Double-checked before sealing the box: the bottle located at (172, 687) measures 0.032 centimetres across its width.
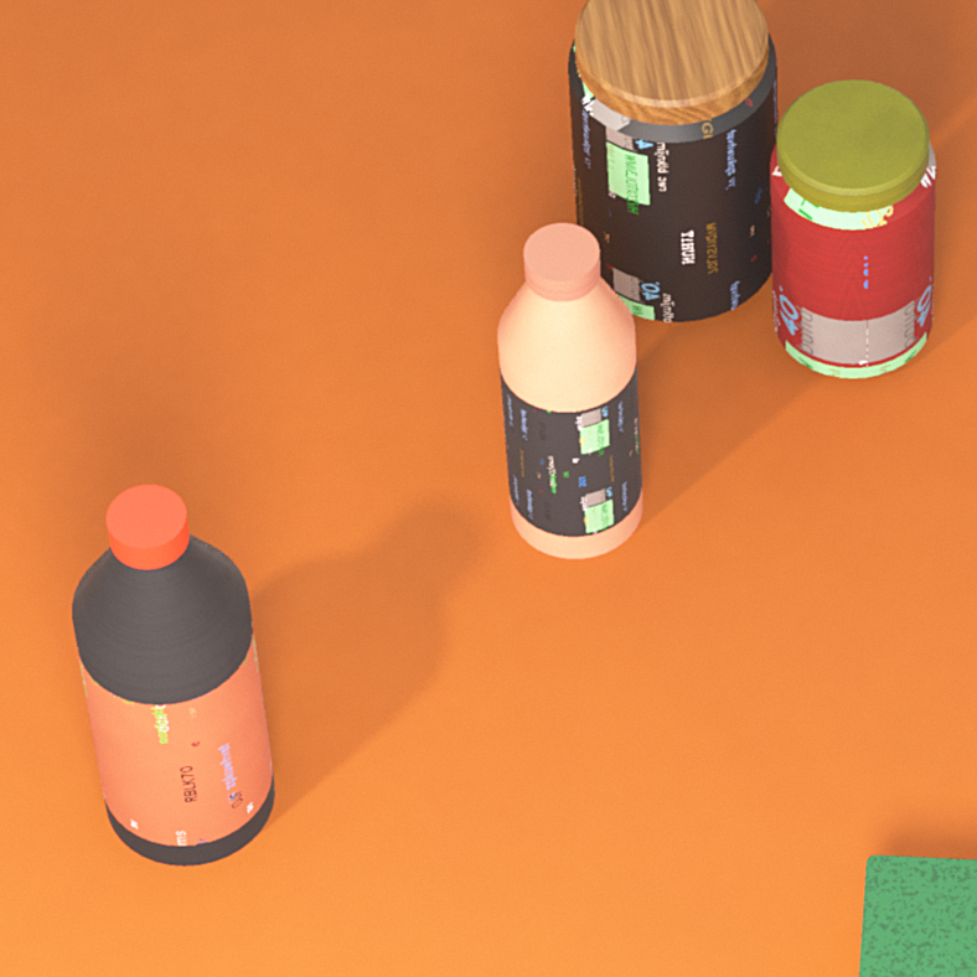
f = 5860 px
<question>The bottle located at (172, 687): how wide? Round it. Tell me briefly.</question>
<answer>About 7 centimetres, going by the photo. Is 0.032 centimetres a typo?</answer>
